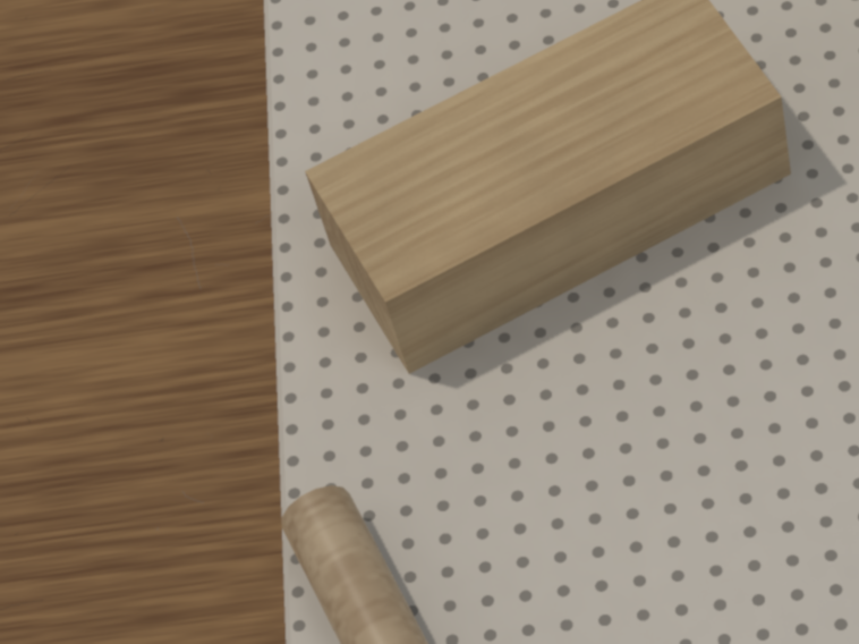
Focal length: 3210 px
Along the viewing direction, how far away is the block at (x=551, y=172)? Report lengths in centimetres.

About 108.3 cm from the camera.

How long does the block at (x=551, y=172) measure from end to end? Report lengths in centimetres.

Approximately 15.6 cm.

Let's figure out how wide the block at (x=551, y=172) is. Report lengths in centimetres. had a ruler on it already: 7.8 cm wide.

That's given as 7.8 cm.

